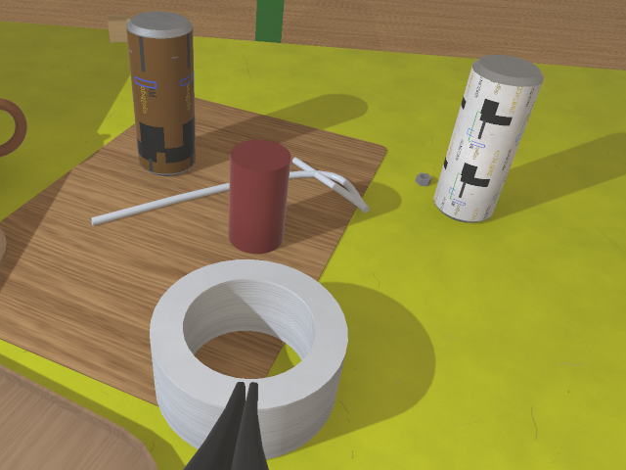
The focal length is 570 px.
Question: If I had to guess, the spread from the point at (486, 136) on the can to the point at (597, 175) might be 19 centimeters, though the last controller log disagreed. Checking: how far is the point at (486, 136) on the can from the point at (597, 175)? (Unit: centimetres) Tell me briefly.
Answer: I get 21.1 centimeters.

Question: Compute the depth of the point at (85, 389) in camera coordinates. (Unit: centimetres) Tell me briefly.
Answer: Looks like 33.4 centimeters.

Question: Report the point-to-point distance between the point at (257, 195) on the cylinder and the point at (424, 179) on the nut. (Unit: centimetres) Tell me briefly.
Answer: 20.1 centimeters

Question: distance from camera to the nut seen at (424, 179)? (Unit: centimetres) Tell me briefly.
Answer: I'd estimate 54.9 centimeters.

